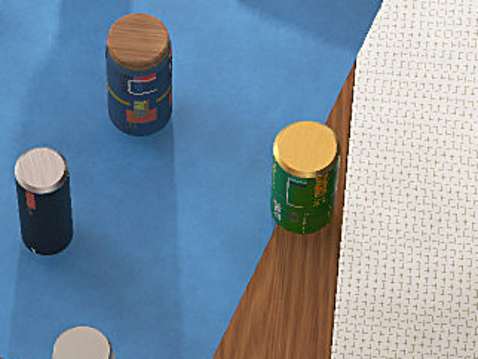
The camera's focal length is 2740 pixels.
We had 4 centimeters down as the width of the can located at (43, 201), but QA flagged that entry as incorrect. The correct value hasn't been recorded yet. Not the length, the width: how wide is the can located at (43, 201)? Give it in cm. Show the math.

Distance ≈ 269.8 cm
Edge pixels: (18, 202), (70, 199)
Apparent size = √((70 - 18)² + (202 - 199)²) = 52 px
Actual size = distance · apparent size / focal length = 269.8 · 52 / 2740 = 5.1 cm
